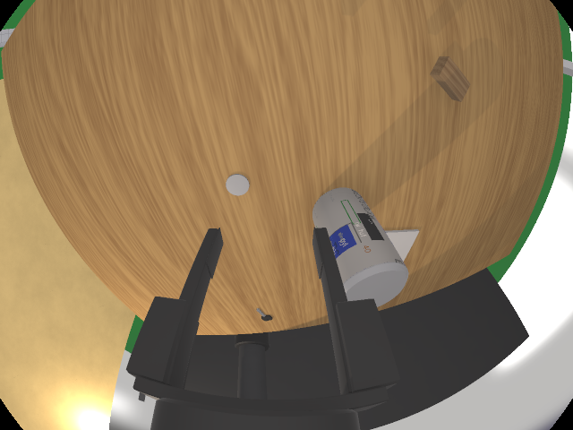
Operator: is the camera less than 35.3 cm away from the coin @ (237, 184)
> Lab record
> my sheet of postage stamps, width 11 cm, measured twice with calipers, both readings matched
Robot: yes
